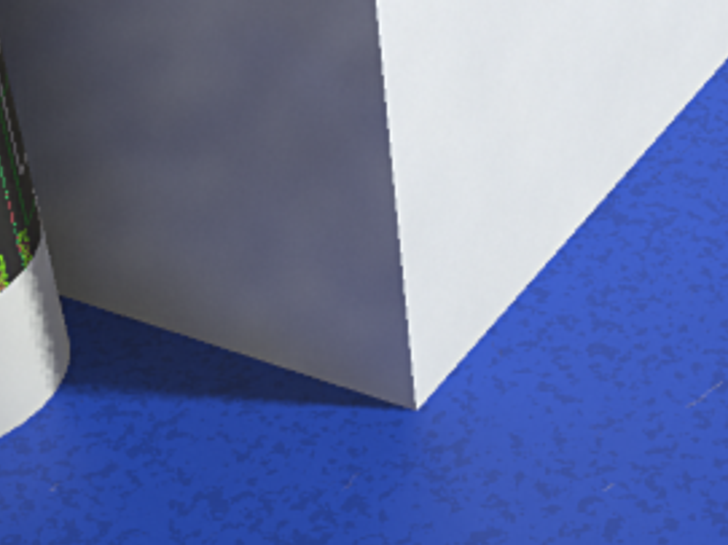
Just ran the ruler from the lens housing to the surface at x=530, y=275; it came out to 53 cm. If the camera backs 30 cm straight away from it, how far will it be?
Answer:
That comes to 83 cm.
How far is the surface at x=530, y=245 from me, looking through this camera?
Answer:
The camera is 52.5 cm from the surface at x=530, y=245.
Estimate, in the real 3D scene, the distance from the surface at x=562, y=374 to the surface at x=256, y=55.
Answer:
Straight line: 11.5 cm.
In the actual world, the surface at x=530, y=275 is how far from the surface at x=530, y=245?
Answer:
I get 0.9 cm.
